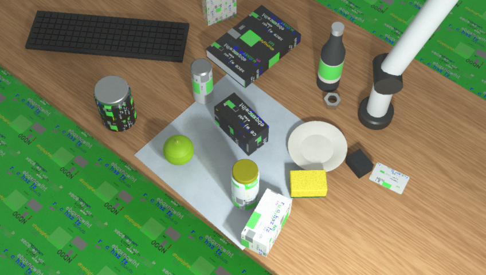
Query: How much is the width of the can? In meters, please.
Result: about 0.05 metres
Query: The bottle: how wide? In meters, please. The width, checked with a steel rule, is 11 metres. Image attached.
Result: It looks closer to 0.06 metres, so I'd double-check that 11 metres.
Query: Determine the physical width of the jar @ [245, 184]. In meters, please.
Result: about 0.06 metres
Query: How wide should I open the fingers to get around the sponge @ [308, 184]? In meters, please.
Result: about 0.09 metres
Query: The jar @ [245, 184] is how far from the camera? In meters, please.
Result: about 1.5 metres
